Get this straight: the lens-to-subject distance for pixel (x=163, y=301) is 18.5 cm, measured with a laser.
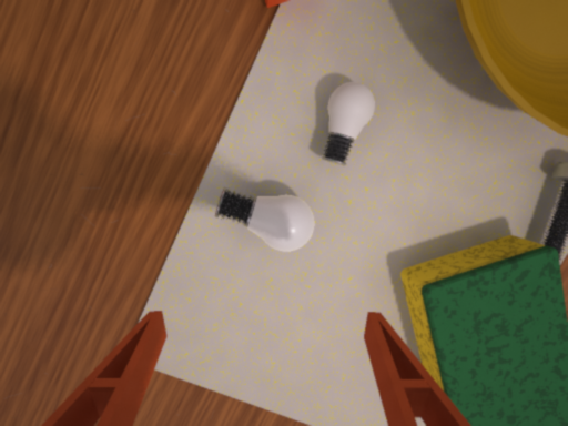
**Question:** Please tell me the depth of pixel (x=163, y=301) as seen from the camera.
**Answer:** 18.5 cm.

